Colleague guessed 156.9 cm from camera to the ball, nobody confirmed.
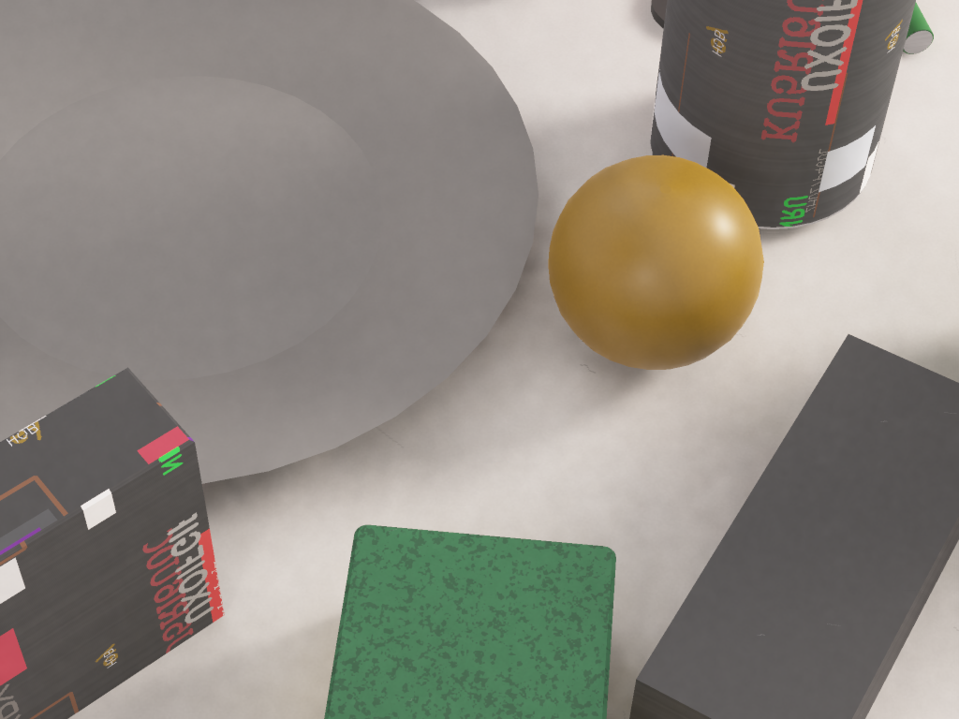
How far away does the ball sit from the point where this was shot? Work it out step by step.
Real size ≈ 5.5 cm
Edges: (560, 215), (751, 310)
Size in the image = √((751 − 560)² + (310 − 215)²) = 213 px
Focal length ≈ 1900 px
Distance = focal length × real size / size in the image = 1900 × 5.5 / 213 = 49.1 cm
